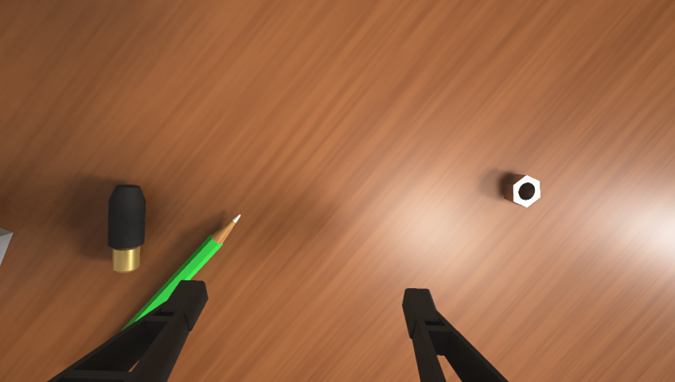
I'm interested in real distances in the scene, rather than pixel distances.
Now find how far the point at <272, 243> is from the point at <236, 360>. roughly 2.9 in
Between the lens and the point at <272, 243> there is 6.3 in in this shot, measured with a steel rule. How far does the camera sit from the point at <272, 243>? 6.3 in
